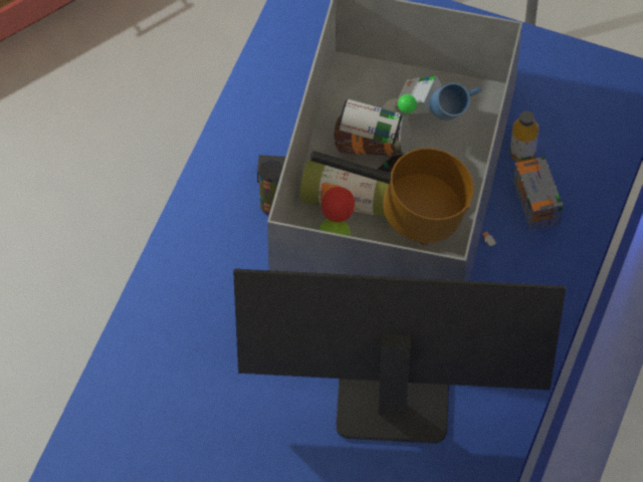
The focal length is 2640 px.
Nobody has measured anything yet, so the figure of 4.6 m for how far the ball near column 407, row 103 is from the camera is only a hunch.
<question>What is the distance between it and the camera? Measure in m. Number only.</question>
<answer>5.49</answer>
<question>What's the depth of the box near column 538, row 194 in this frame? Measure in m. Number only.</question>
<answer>5.44</answer>
